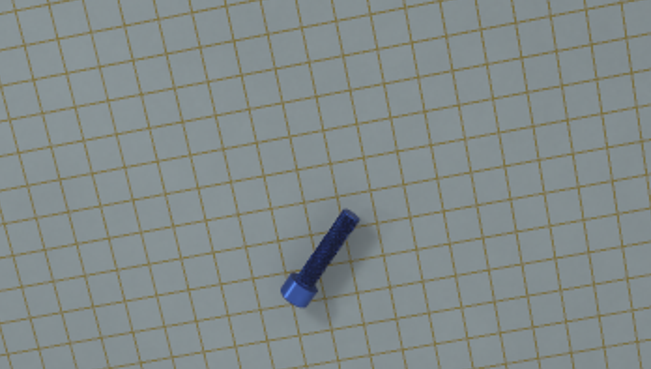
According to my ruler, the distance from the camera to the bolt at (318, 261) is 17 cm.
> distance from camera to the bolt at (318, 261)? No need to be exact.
17 cm
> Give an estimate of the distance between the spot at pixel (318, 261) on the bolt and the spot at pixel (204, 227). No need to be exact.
~2 cm
